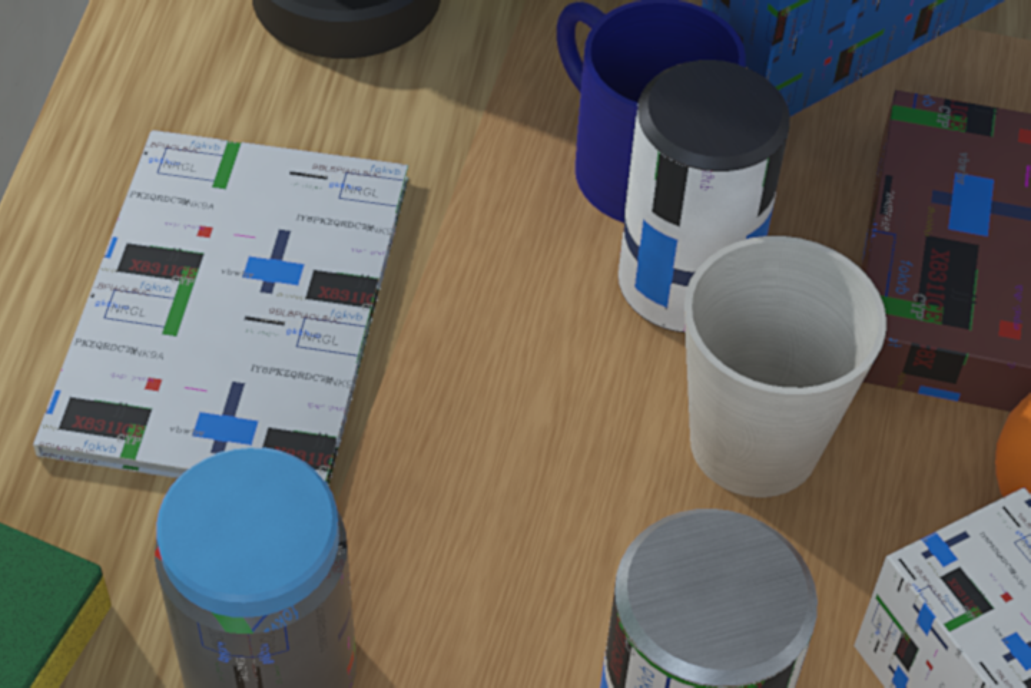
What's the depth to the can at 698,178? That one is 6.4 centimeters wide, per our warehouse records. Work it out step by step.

Actual span = 6.4 cm, as given
Opposite edges: (629, 182), (770, 210)
Apparent span = sqrt((770 - 629)^2 + (210 - 182)^2) = 144 px
Focal length ≈ 1900 px
Distance from the camera = focal length * actual span / apparent span = 1900 * 6.4 / 144 = 84.4 cm
